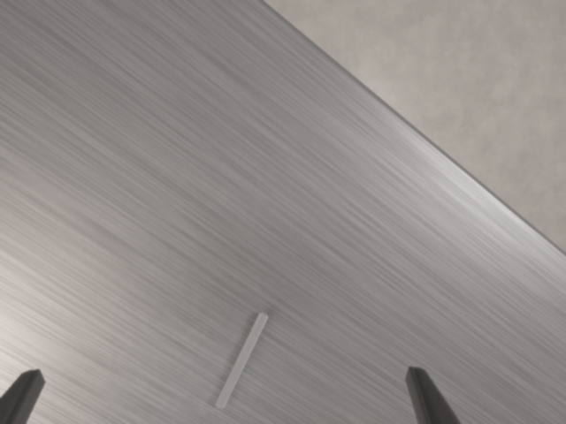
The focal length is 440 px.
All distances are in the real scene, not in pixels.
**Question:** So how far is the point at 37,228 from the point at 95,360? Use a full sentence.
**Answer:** The straight-line distance between the point at 37,228 and the point at 95,360 is 60 mm.

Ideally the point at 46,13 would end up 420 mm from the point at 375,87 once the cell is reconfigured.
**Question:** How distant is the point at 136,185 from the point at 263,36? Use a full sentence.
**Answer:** As the crow flies, the point at 263,36 to the point at 136,185 is 76 mm.

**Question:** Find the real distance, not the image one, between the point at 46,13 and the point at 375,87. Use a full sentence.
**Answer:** A string stretched from the point at 46,13 to the point at 375,87 would measure 1006 mm.

